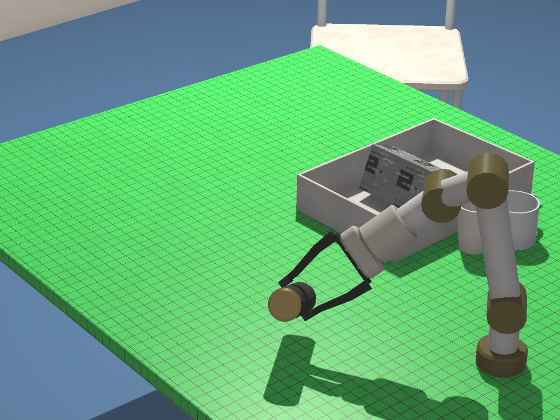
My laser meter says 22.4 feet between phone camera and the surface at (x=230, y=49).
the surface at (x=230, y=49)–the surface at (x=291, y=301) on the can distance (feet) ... 13.5
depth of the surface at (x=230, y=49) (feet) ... 22.4
